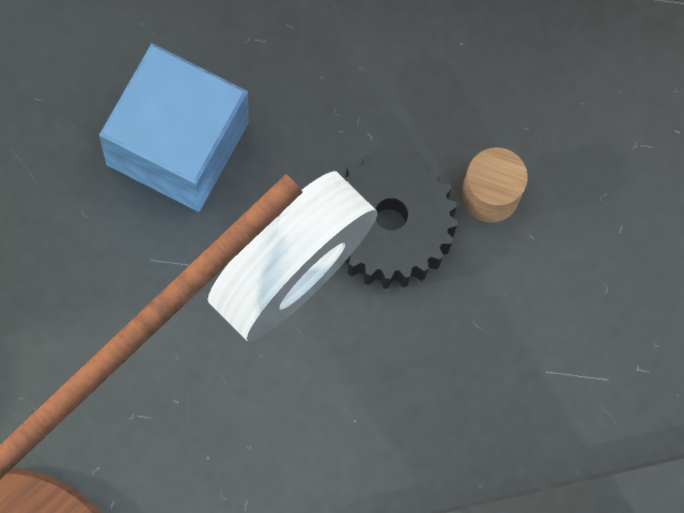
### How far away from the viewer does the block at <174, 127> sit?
roughly 90 centimetres

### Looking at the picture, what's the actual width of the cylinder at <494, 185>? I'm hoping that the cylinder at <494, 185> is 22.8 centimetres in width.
roughly 2.5 centimetres

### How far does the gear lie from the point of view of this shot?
roughly 91.9 centimetres

